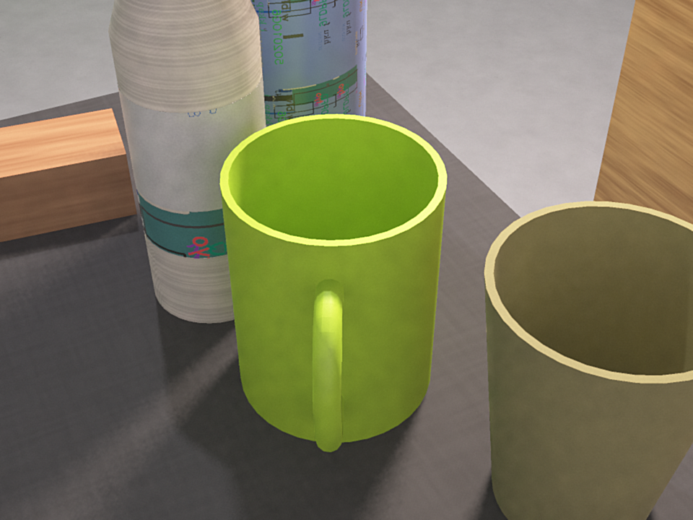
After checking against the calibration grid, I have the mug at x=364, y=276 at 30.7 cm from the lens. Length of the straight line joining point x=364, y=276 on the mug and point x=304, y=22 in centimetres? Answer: 13.1 cm
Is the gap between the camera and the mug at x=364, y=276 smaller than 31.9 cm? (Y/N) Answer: Y
